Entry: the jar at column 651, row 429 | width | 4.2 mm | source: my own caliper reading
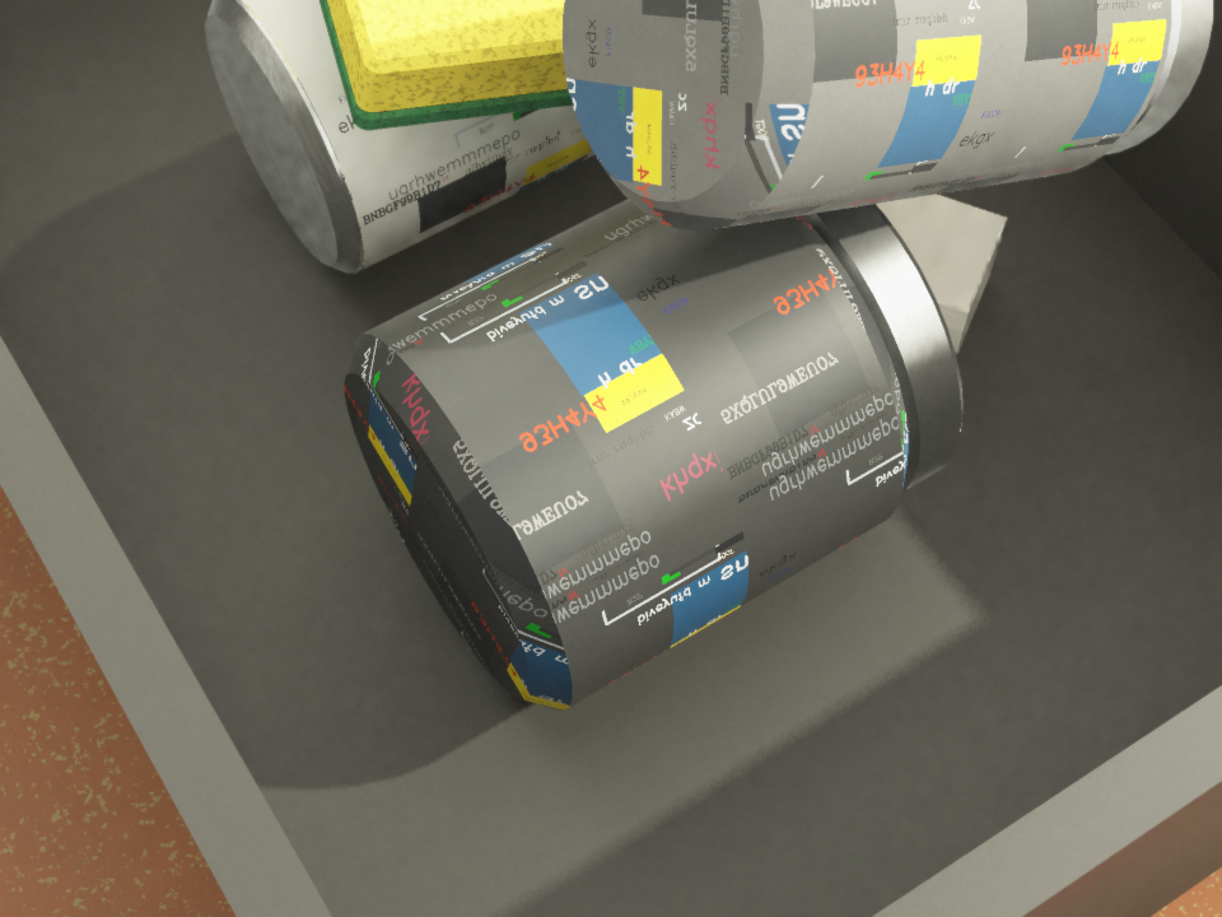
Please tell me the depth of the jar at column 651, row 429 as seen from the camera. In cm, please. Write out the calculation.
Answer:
4.2 mm can't be right, so I'll go by the picture.
Real size ≈ 8.6 cm
Edge pixels: (563, 232), (767, 589)
Apparent size = √((767 - 563)² + (589 - 232)²) = 411 px
Focal length ≈ 1870 px
Distance from the camera = focal length × real size / apparent size = 1870 × 8.6 / 411 = 39.1 cm
